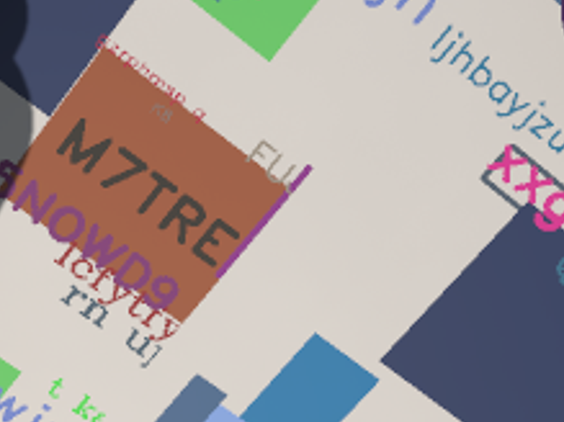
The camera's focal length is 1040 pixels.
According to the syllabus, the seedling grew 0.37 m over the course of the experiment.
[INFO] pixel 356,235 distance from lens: 0.28 m
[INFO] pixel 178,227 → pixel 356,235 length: 0.05 m
